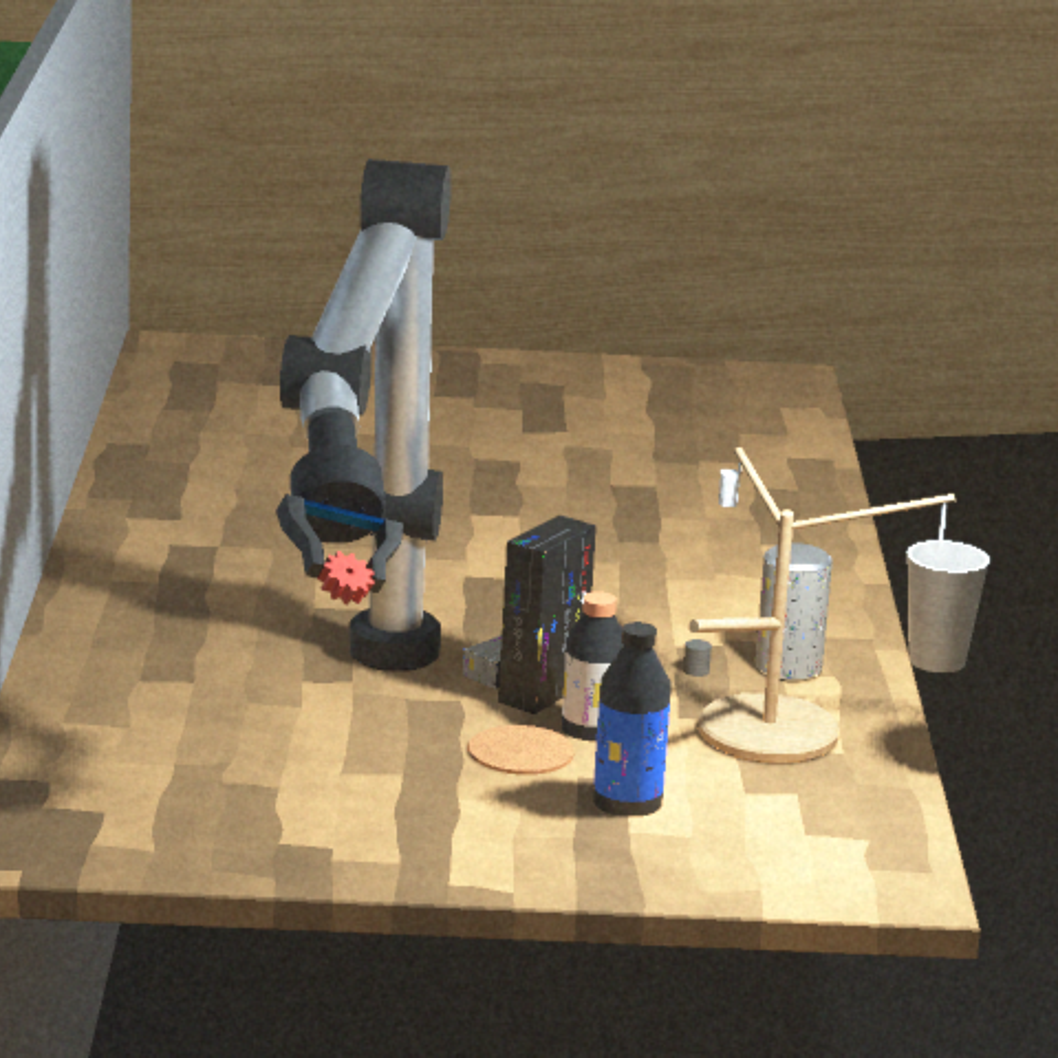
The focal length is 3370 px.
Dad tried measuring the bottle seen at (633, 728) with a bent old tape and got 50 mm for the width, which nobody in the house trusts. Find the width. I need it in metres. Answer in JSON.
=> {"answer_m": 0.06}
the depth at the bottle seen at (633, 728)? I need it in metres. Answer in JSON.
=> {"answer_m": 2.94}
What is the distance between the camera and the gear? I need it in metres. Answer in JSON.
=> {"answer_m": 2.88}
